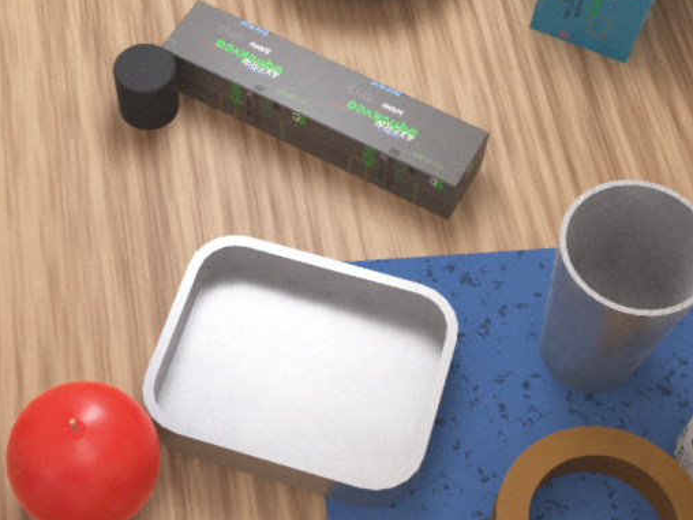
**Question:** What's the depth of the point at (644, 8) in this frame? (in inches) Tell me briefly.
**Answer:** 32 in from the camera.

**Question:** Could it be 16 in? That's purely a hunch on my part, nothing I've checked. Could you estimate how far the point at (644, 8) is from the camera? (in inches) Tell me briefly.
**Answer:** Somewhere near 32 in.

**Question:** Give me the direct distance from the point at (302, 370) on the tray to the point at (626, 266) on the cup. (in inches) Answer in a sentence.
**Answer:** It's about 7 in.

